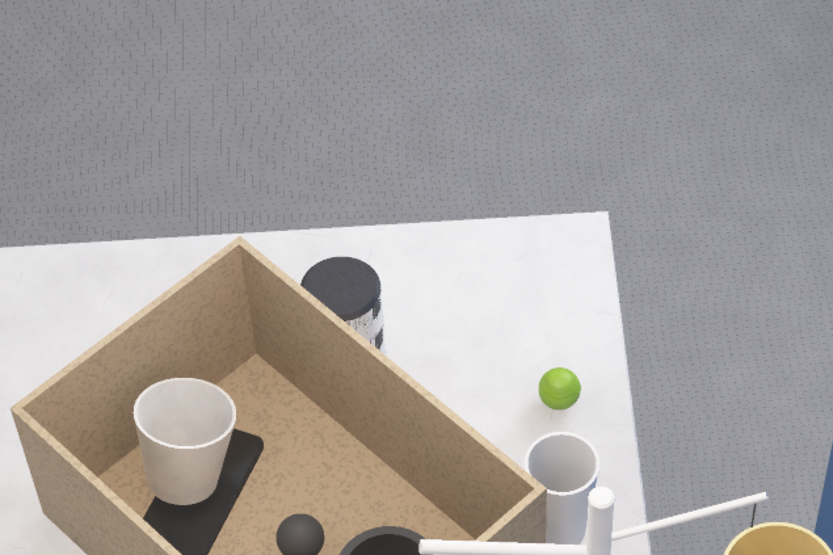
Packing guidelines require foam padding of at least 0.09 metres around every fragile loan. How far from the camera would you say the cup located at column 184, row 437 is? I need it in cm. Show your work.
Actual span ≈ 11.2 cm
Opposite edges: (184, 378), (184, 504)
Span in pixels = 504 − 378 = 126 px
Focal length ≈ 2350 px
Distance = focal length × actual span ÷ span in pixels = 2350 × 11.2 ÷ 126 = 208.9 cm
